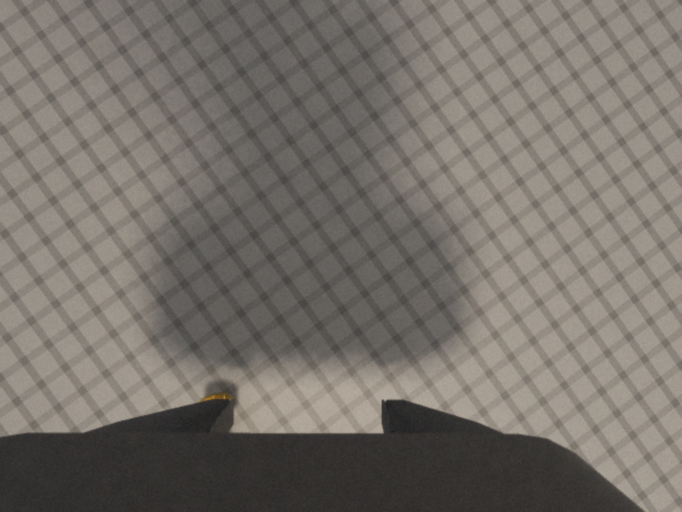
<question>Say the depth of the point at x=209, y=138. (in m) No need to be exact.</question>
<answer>0.12 metres</answer>
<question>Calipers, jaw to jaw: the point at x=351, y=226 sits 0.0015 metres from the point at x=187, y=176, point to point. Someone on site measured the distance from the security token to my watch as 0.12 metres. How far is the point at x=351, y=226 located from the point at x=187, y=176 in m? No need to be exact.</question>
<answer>I think there's been a mix-up: it looks like 0.07 metres, not 0.0015 metres.</answer>
